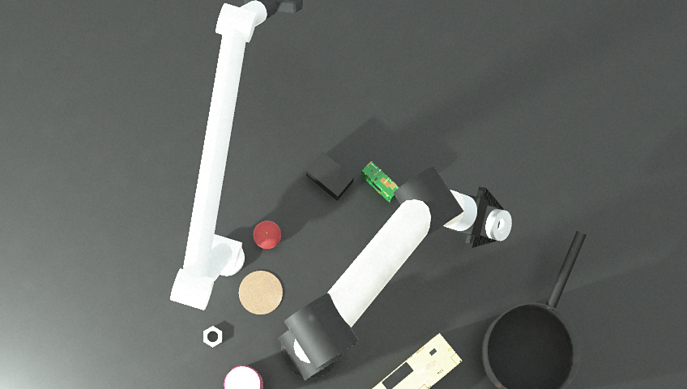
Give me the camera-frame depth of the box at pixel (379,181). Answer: 3.14 metres
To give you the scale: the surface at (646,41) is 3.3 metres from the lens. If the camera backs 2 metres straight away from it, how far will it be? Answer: 5.3 metres
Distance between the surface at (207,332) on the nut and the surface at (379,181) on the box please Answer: 0.49 metres
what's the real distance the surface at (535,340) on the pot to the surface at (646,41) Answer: 0.72 metres
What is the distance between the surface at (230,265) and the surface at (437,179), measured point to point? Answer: 0.49 metres
